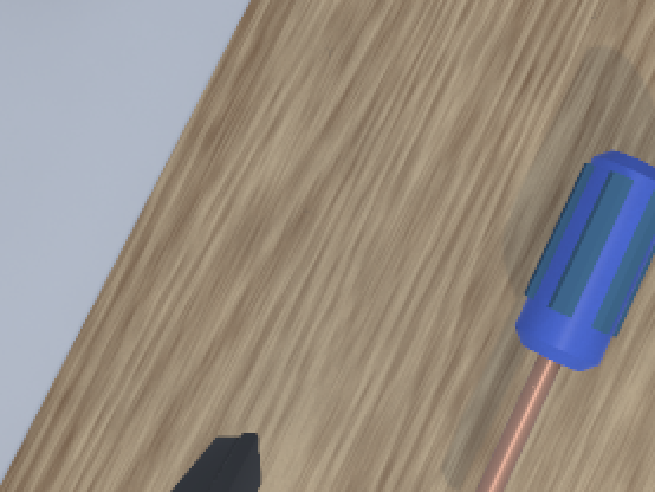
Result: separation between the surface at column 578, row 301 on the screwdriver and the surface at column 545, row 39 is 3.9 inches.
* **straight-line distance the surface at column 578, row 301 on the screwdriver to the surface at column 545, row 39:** 3.9 inches.
